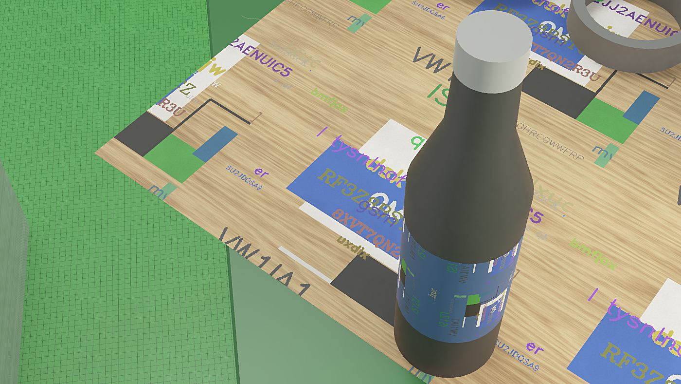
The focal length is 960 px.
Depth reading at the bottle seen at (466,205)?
About 42.5 cm.

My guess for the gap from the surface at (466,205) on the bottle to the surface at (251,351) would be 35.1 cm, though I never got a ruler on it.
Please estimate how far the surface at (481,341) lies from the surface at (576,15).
About 28.9 cm.

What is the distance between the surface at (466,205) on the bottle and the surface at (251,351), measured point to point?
About 18.7 cm.

